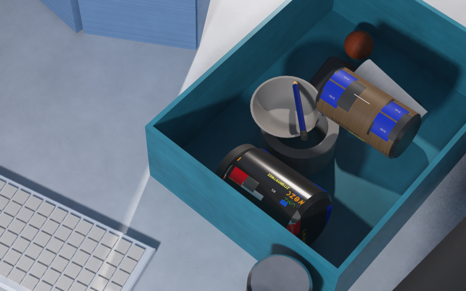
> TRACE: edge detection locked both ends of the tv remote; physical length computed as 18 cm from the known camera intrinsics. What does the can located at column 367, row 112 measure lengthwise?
13.2 cm
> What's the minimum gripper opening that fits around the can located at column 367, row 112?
6.5 cm
